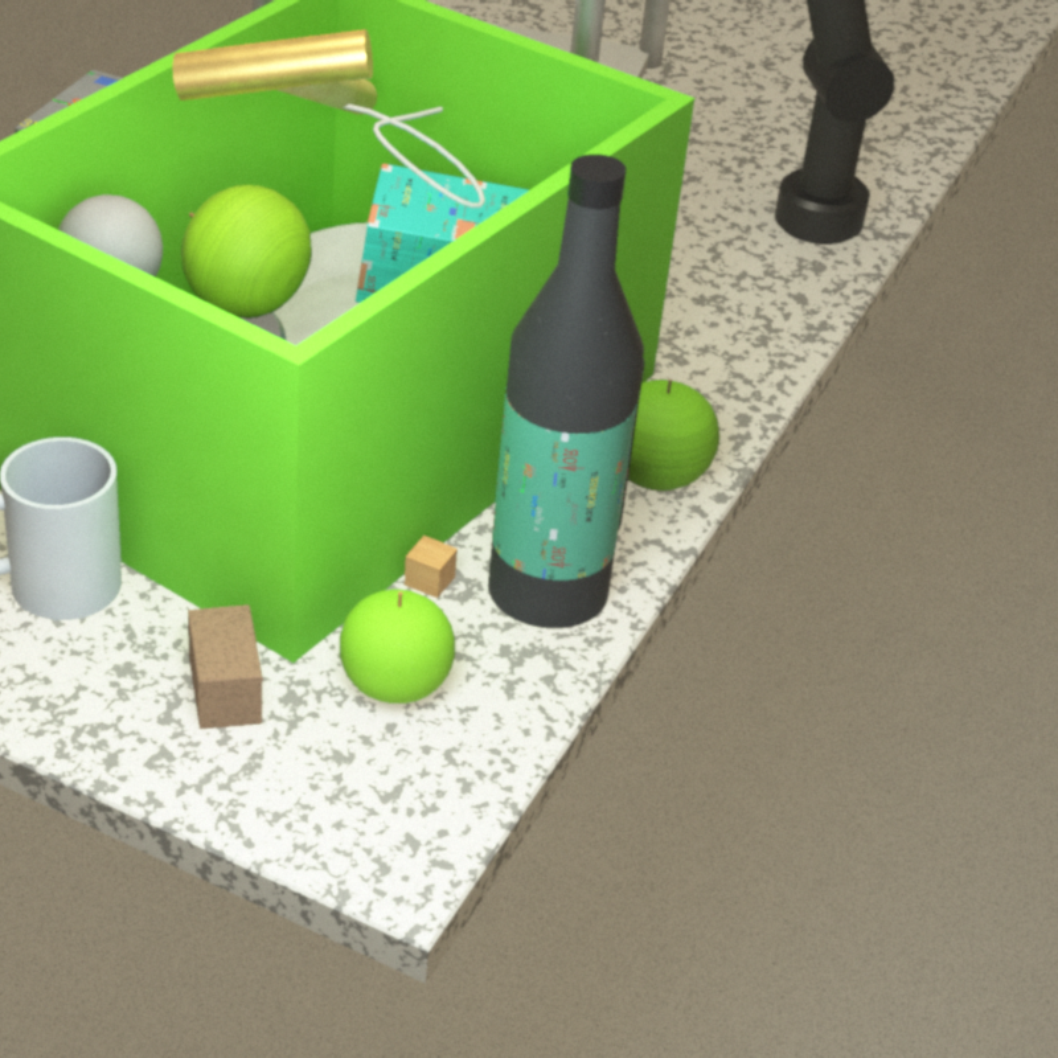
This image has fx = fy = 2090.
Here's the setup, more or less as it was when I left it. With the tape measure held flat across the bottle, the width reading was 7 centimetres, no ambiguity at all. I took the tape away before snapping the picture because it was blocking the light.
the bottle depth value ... 113 centimetres
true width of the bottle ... 7 centimetres
